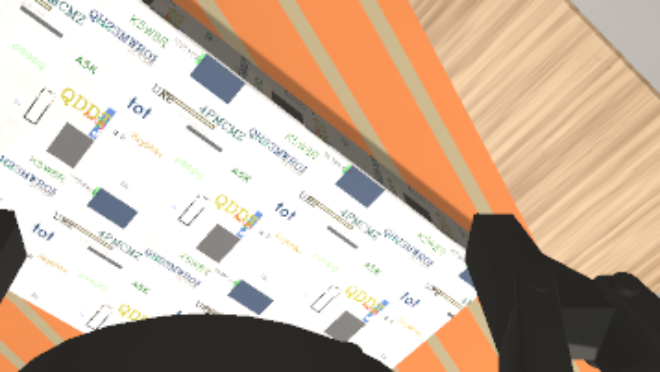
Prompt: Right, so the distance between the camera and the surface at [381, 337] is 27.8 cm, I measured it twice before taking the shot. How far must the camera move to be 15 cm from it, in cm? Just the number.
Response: 12.8

